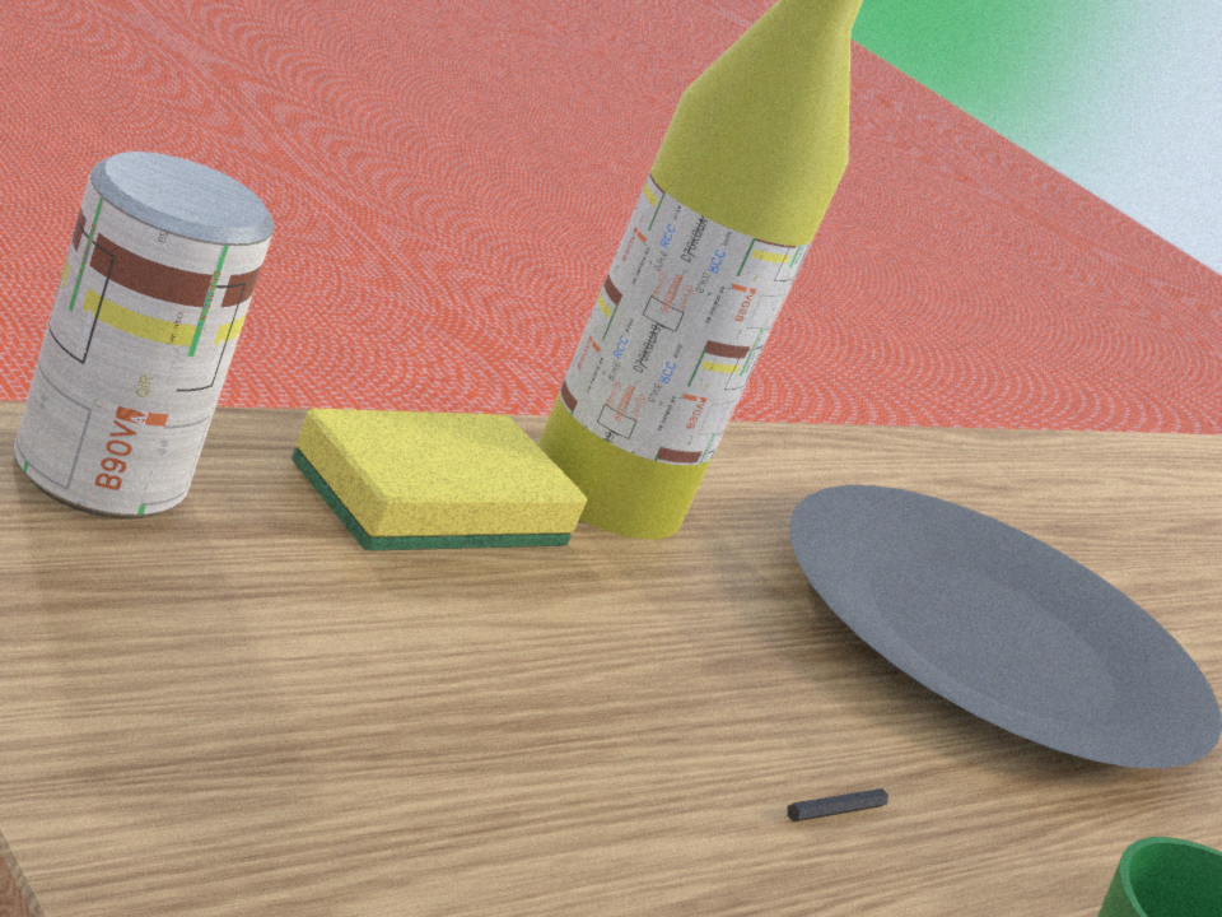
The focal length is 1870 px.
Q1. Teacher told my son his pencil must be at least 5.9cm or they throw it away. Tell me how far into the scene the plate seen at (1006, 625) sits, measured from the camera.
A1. roughly 89.7cm

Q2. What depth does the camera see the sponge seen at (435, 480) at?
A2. roughly 75.7cm

